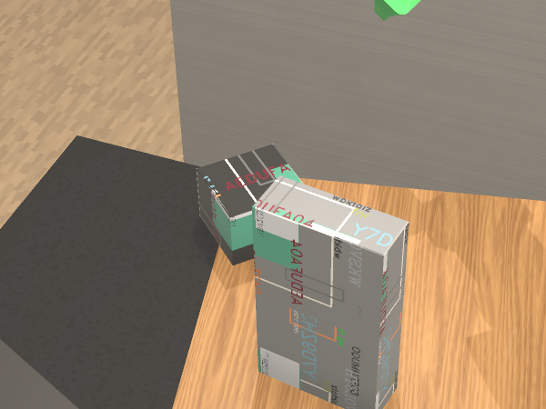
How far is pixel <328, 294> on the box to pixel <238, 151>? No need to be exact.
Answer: About 23 inches
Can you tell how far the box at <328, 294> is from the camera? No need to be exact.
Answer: About 34 inches
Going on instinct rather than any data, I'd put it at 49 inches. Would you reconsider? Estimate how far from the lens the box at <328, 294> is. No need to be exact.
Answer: About 34 inches
